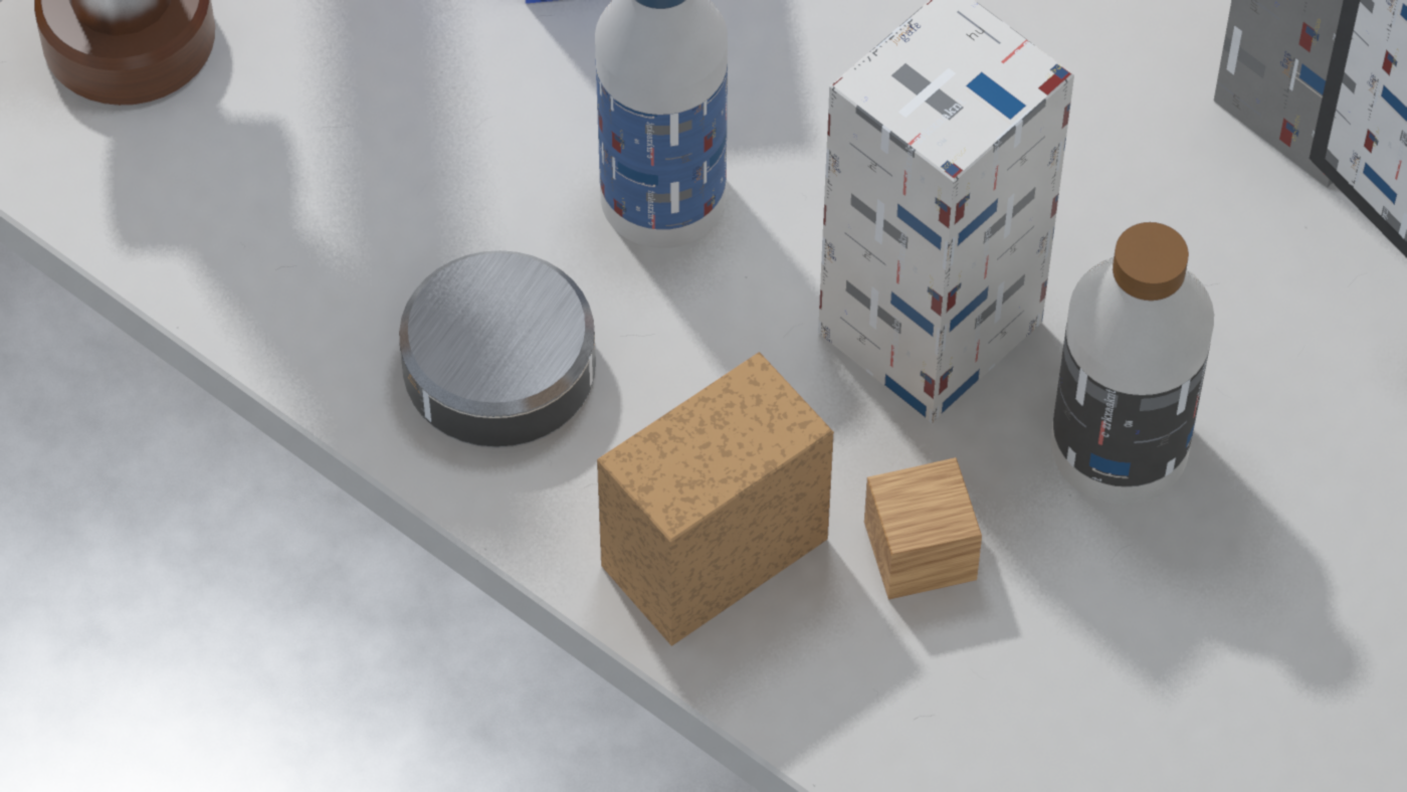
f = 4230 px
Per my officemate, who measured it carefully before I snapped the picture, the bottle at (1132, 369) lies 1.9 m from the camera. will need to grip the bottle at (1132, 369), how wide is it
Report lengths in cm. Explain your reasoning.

Depth = 190.0 cm (from the question)
Edges: (1063, 350), (1203, 375)
Span in the image = √((1203 - 1063)² + (375 - 350)²) = 142 px
Actual span = depth · span in the image / focal length = 190.0 · 142 / 4230 = 6.4 cm
